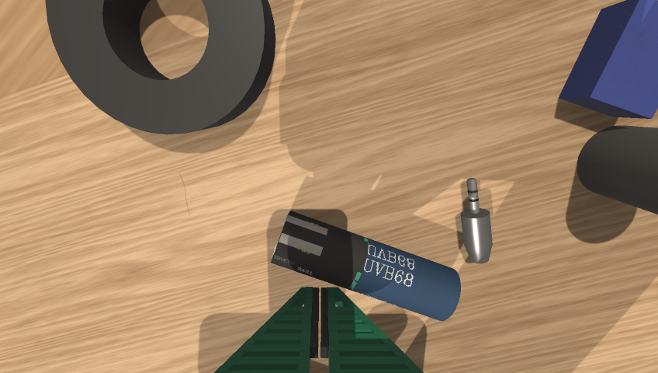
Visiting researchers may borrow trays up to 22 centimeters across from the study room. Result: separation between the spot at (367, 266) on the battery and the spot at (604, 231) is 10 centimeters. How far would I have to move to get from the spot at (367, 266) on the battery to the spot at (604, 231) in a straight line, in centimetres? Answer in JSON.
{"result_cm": 10}

